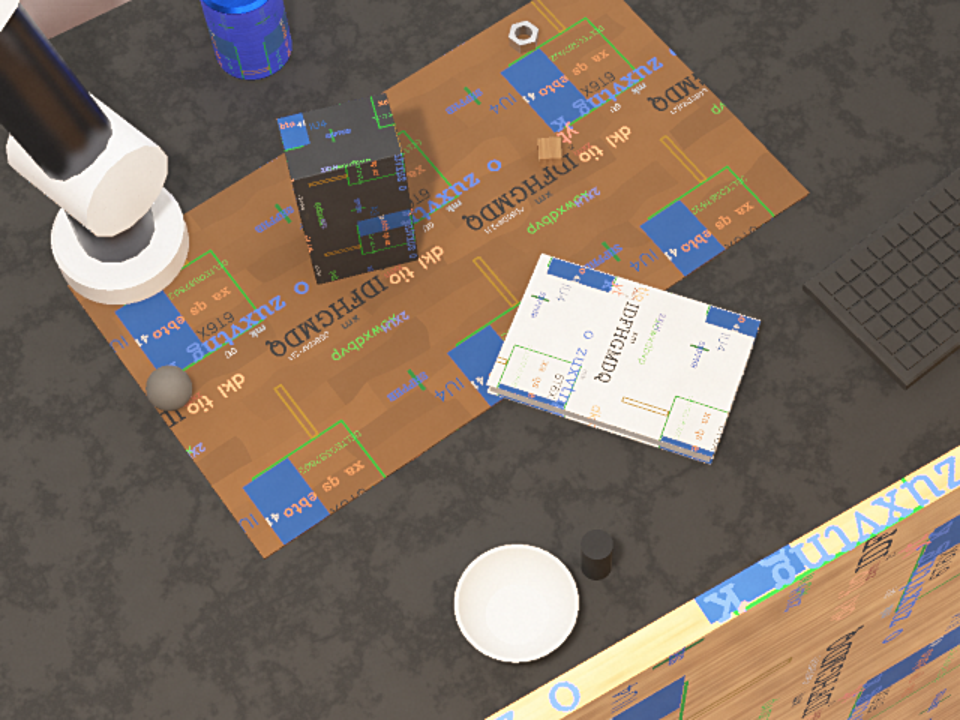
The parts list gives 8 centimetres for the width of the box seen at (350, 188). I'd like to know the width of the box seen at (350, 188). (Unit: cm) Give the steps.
Physical span ≈ 8.0 cm (from the question)
Answer: 8.0 cm
